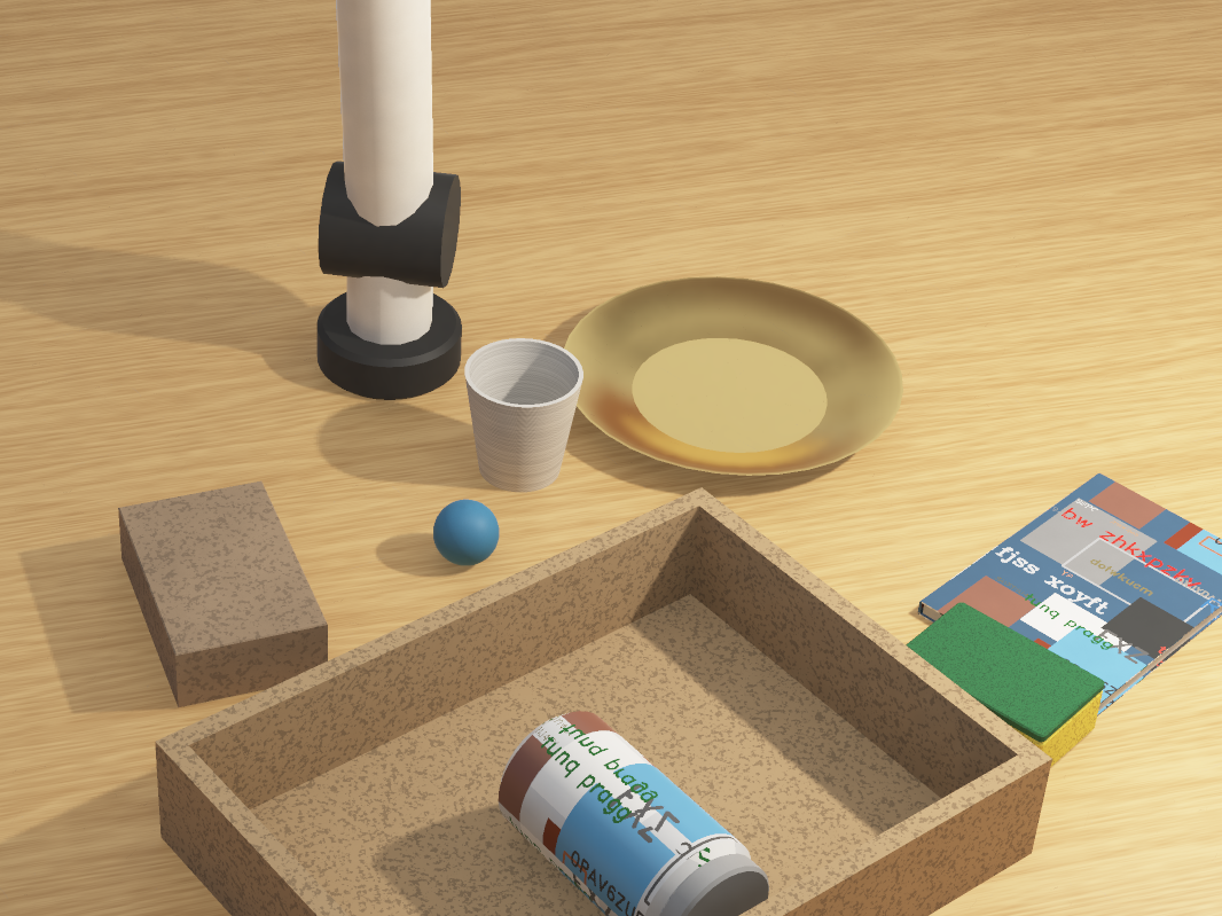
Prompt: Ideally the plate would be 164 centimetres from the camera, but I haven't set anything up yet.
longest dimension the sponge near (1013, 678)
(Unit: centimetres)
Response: approx. 11 centimetres

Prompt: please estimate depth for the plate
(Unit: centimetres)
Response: approx. 189 centimetres

